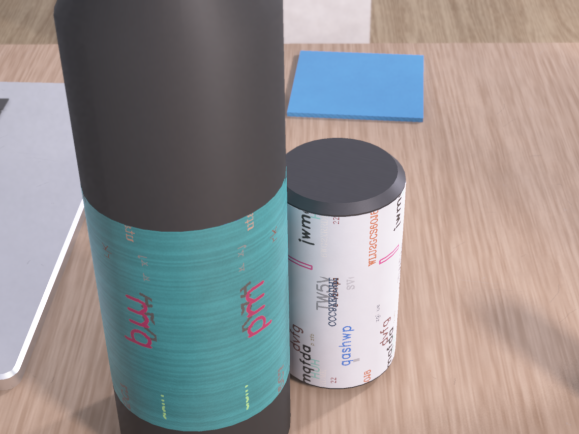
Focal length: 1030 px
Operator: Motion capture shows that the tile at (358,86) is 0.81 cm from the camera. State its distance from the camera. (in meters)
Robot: It looks closer to 0.81 m, so I'd double-check that 0.81 cm.
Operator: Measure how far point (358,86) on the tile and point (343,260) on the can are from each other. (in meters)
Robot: Roughly 0.343 m in a straight line.
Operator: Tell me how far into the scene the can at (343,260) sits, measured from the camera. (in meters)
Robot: The depth is 0.492 m.
